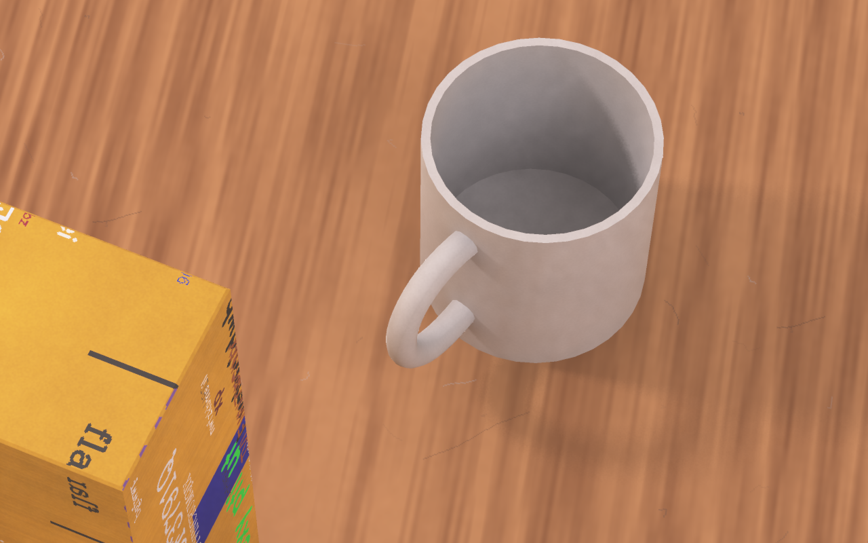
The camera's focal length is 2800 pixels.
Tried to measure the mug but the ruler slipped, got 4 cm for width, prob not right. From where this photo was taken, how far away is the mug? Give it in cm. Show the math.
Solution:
True size ≈ 7.7 cm
Endpoints: (420, 193), (651, 232)
Apparent size = √((651 − 420)² + (232 − 193)²) = 234 px
Distance from the camera = focal length × true size ÷ apparent size = 2800 × 7.7 ÷ 234 = 92.1 cm
